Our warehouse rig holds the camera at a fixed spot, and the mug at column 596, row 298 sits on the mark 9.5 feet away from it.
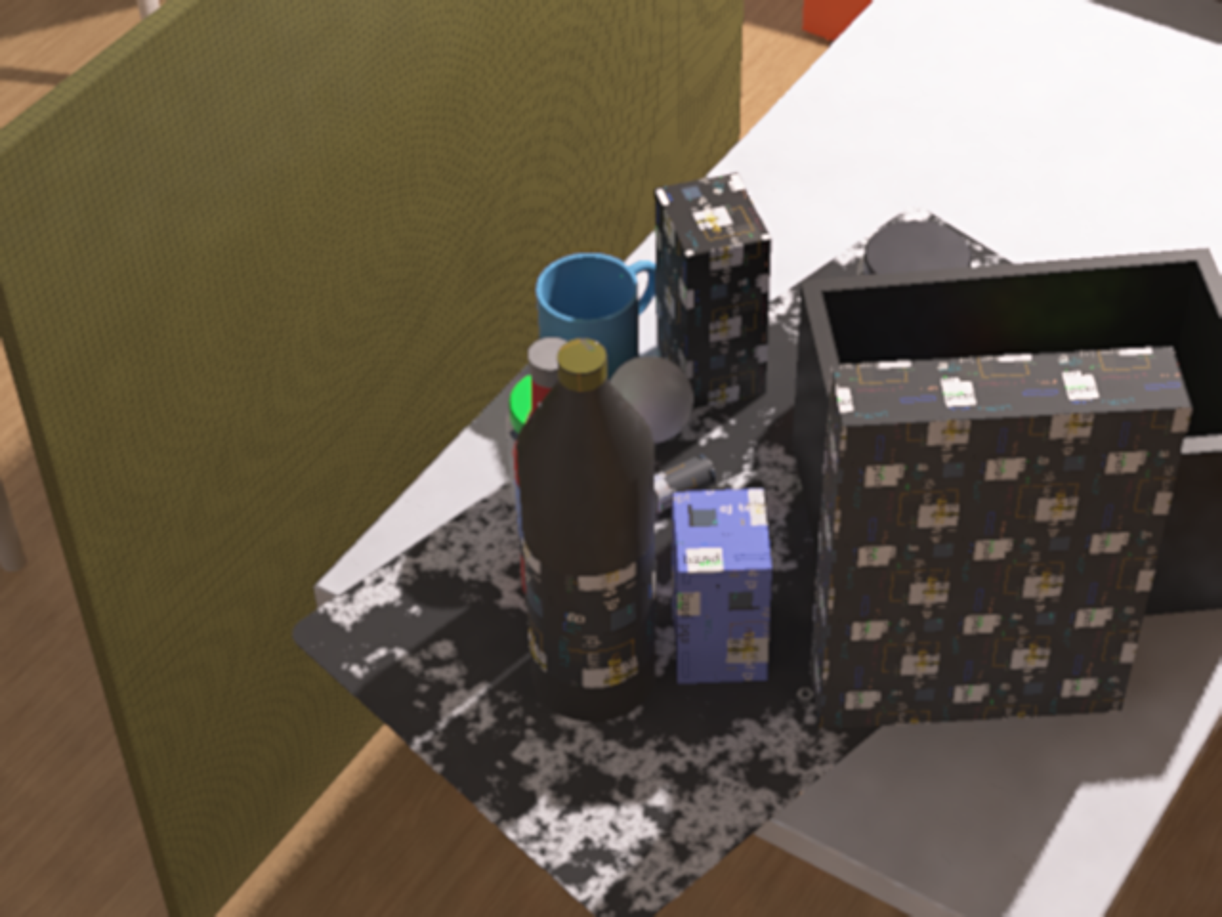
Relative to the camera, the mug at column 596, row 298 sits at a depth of 9.5 feet.
